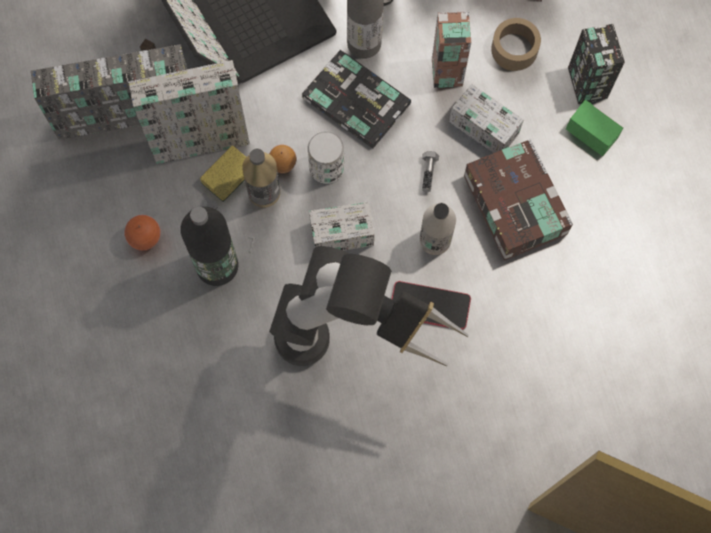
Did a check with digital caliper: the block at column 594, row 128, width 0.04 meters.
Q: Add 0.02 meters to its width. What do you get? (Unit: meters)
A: 0.06 meters
